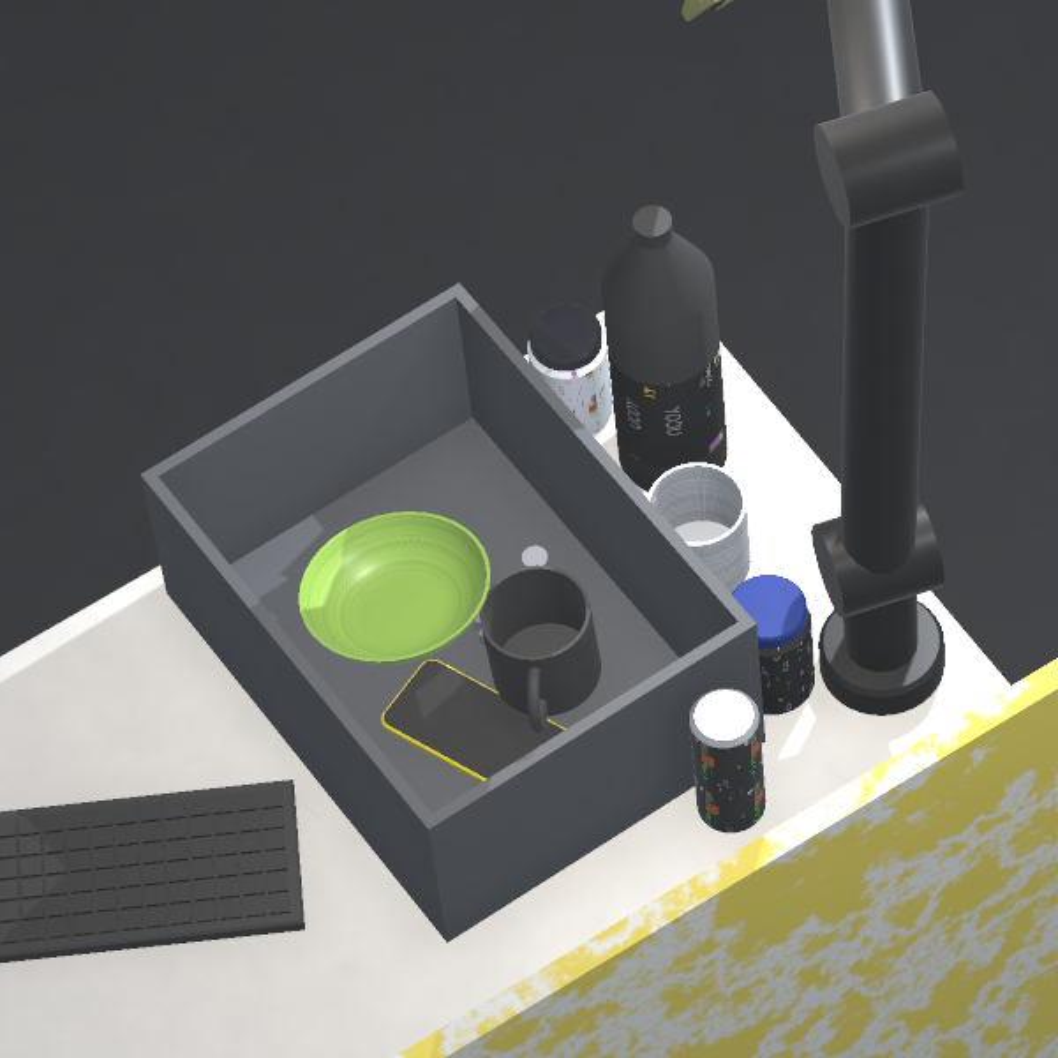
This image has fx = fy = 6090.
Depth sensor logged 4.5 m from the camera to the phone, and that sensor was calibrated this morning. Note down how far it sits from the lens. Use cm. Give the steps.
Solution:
Distance = 450.0 cm (given)
No estimate is needed, so the answer is 450.0 cm.
